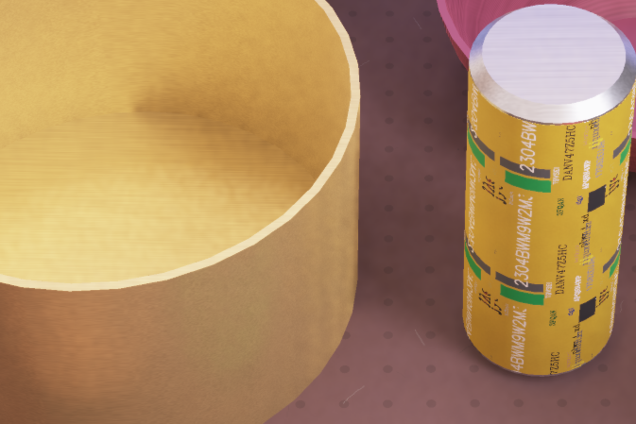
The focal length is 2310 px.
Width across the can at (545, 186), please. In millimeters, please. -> 52 mm
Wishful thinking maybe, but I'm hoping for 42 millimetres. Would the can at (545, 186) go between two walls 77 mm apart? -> yes
